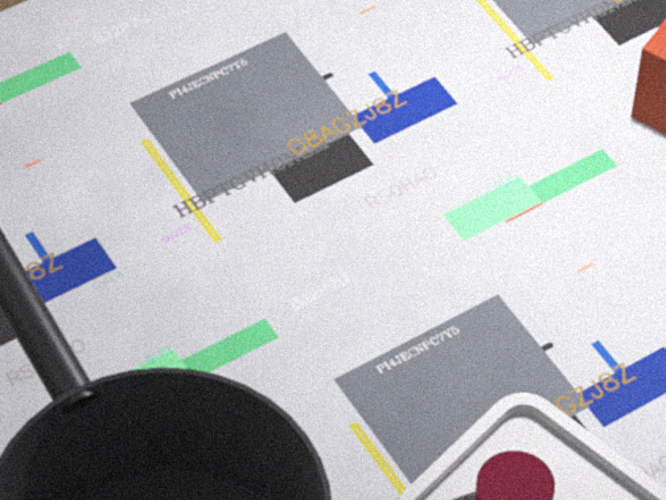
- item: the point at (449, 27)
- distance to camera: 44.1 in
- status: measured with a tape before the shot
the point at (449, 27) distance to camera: 44.1 in
